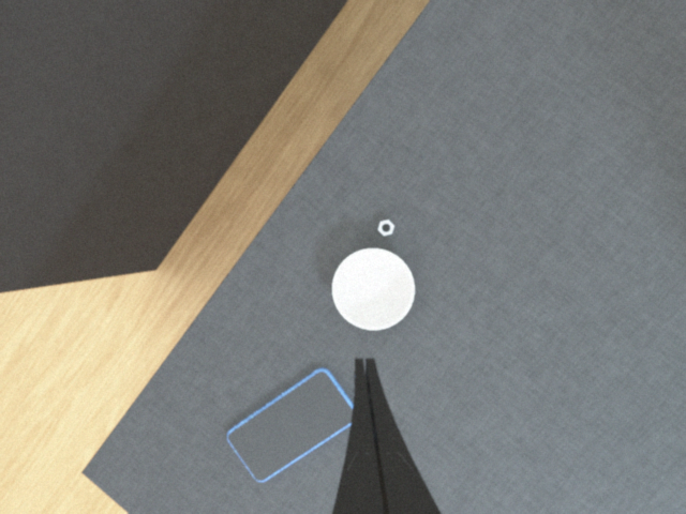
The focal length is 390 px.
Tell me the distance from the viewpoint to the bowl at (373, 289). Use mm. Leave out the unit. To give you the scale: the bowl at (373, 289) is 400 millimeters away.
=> 400
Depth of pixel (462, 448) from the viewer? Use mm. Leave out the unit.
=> 402
